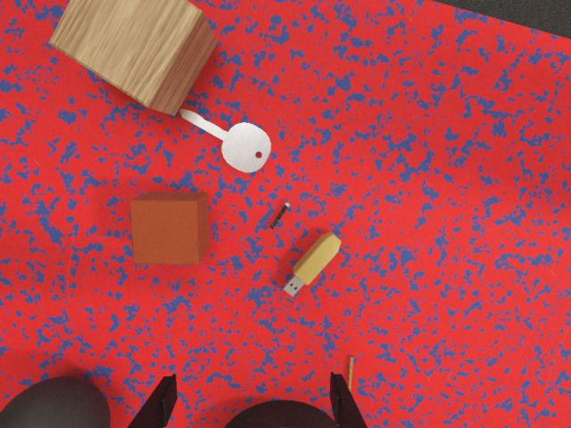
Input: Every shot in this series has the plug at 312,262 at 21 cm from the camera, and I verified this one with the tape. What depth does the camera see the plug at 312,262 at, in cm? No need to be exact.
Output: 21 cm
